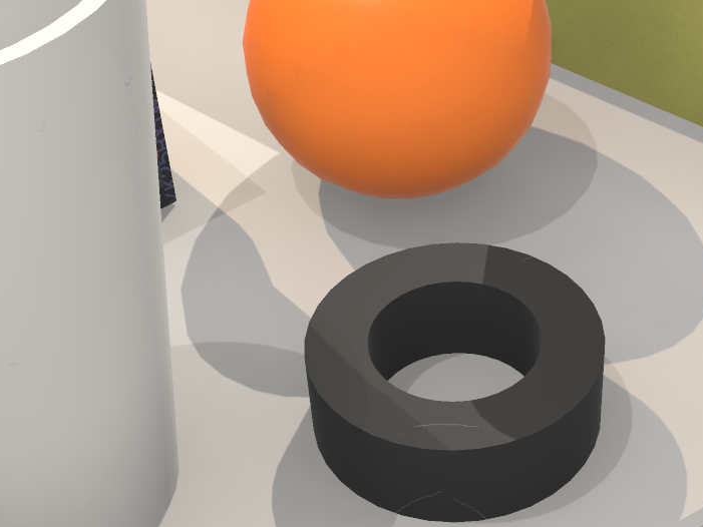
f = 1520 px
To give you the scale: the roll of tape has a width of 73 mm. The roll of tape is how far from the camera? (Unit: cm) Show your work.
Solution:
Physical span = 7.3 cm (from the question)
Opposite edges: (308, 382), (602, 382)
Span in pixels = 602 - 308 = 294 px
Depth = focal length × physical span / span in pixels = 1520 × 7.3 / 294 = 37.7 cm
